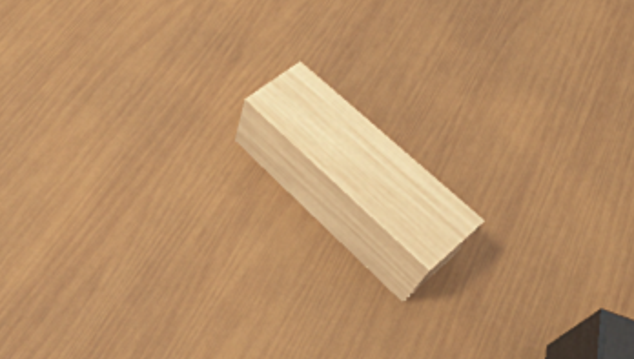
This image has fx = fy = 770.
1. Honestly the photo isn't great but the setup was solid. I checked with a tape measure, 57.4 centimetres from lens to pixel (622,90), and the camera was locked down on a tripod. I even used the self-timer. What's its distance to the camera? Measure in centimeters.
57.4 centimetres
